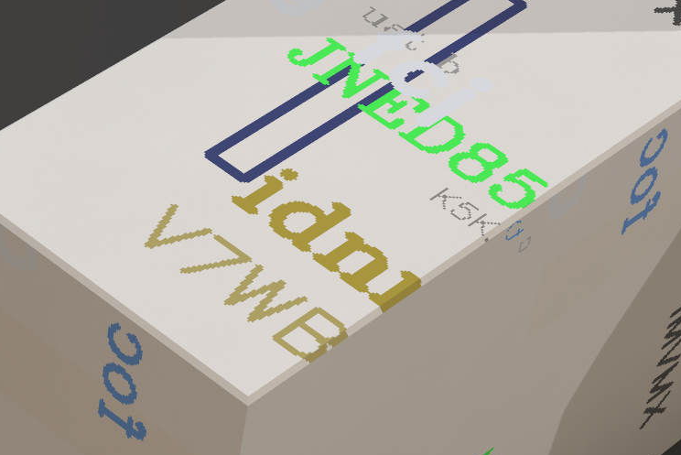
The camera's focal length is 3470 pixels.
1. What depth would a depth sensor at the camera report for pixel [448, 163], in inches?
20.5 in
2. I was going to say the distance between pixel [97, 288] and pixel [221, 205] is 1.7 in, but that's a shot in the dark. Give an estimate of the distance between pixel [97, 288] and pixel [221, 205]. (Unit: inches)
1 in
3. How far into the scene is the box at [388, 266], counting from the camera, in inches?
19.8 in
